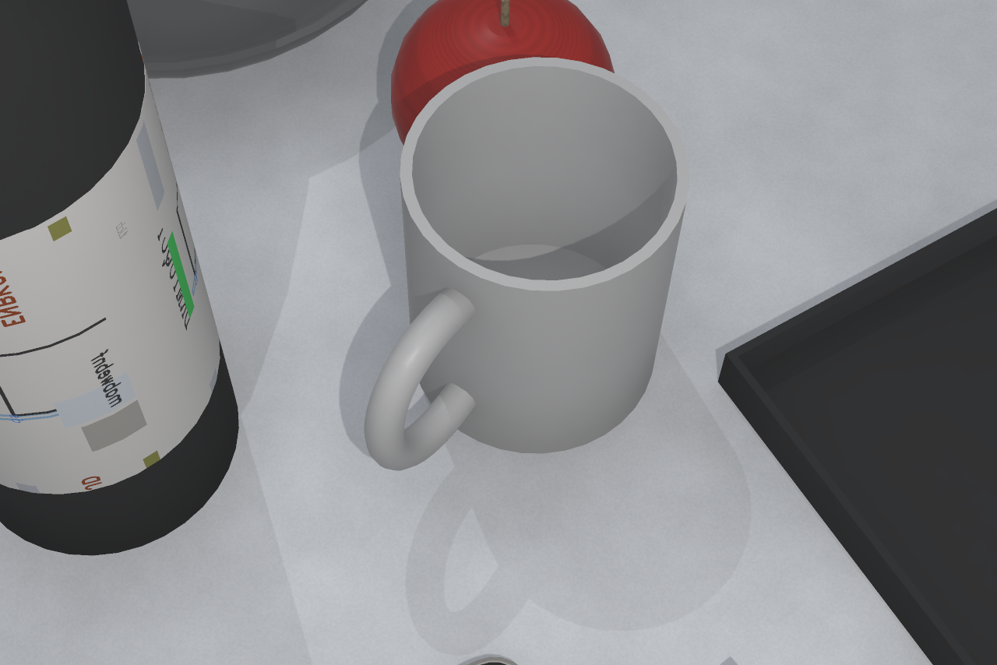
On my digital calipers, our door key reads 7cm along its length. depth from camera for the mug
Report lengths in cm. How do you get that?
True span ≈ 11.1 cm
Endpoints: (506, 449), (560, 58)
Span in pixels = √((560 - 506)² + (449 - 58)²) = 395 px
Focal length ≈ 1580 px
Distance from the camera = focal length · true span / span in pixels = 1580 · 11.1 / 395 = 44.4 cm
